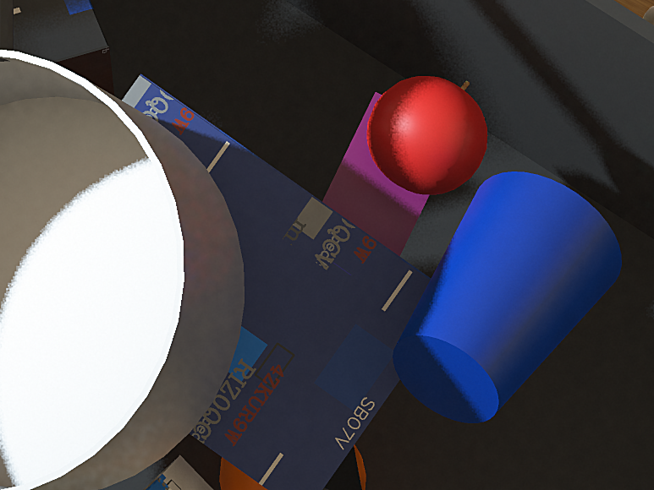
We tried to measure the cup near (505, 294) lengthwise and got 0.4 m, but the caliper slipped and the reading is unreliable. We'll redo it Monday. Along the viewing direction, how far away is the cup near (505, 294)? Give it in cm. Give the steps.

True size ≈ 12.1 cm
Edge pixels: (450, 418), (570, 190)
Apparent size = √((570 - 450)² + (418 - 190)²) = 258 px
Focal length ≈ 2910 px
Depth = focal length · true size / apparent size = 2910 · 12.1 / 258 = 136.5 cm
